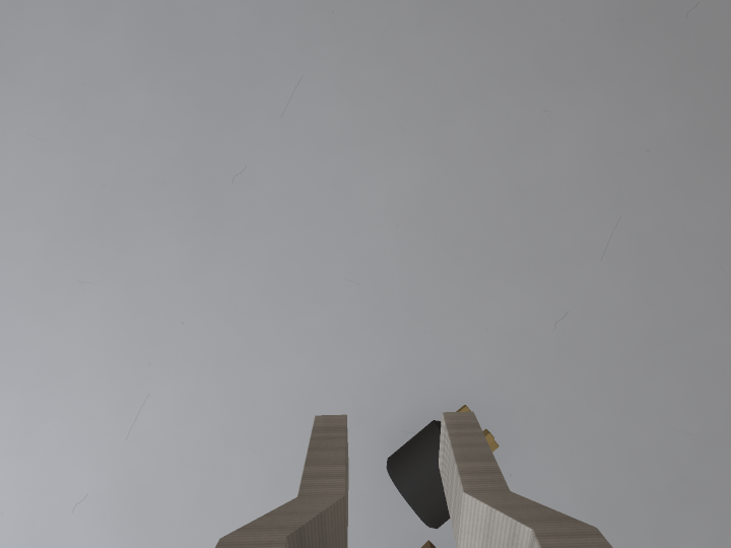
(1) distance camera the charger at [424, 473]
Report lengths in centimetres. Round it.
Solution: 23
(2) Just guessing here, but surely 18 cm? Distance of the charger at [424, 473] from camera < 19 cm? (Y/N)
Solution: N
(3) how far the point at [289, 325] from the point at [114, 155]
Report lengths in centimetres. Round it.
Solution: 15
